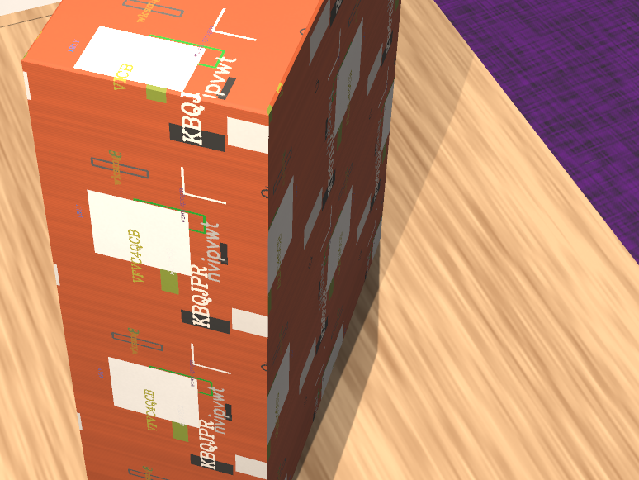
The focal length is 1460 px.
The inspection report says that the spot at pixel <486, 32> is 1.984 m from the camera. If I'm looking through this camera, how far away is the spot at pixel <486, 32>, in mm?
1984
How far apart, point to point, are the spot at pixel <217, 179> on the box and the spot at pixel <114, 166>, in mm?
27
